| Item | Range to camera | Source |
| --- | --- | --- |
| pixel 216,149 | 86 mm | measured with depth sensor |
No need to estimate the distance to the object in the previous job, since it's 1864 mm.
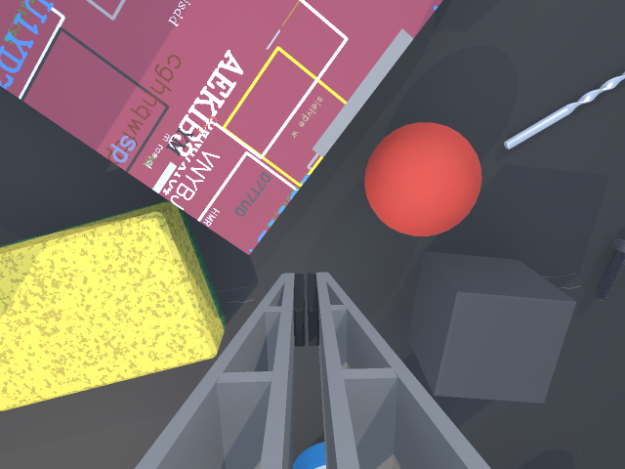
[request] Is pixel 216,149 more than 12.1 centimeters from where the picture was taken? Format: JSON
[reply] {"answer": false}
